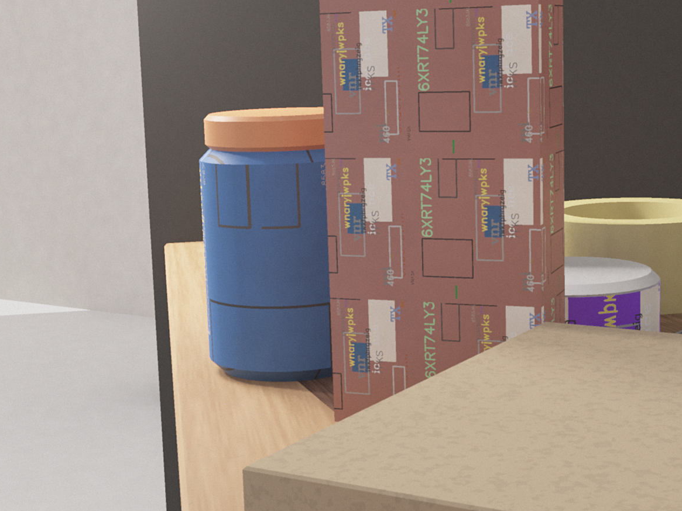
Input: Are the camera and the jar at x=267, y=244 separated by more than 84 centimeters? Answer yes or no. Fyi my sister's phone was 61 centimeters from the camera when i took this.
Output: no
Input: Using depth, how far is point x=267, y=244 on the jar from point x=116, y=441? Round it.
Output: about 285 centimeters
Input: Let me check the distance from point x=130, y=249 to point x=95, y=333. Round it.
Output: about 39 centimeters
